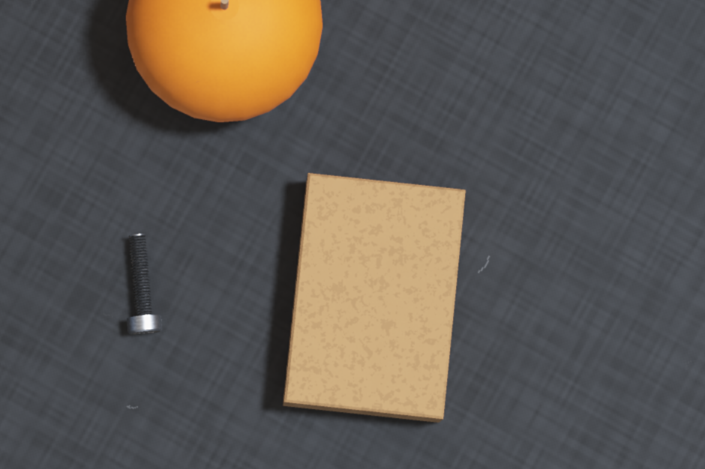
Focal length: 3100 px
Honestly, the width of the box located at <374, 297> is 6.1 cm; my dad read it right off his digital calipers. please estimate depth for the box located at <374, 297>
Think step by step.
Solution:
Physical size: about 6.1 cm (as stated)
Edge pixels: (294, 289), (453, 306)
Size in pixels = sqrt((453 - 294)^2 + (306 - 289)^2) = 160 px
Depth = focal length * physical size / size in pixels = 3100 * 6.1 / 160 = 118.2 cm
